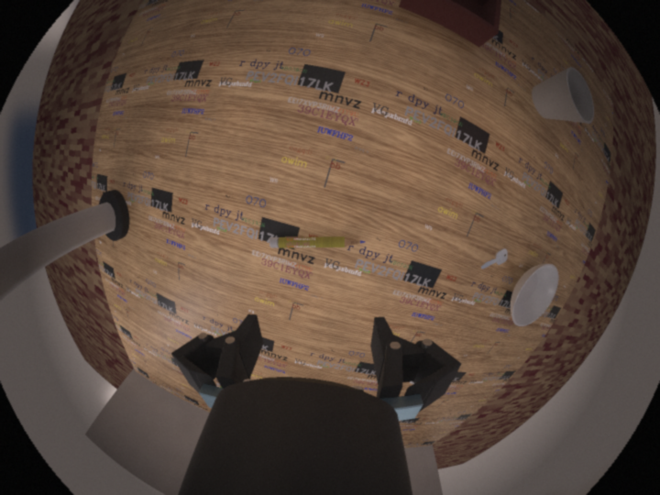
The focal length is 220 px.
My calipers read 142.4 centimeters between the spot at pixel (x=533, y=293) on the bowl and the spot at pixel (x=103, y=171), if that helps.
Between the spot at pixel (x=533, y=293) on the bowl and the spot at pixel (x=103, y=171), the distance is 142.4 centimeters.
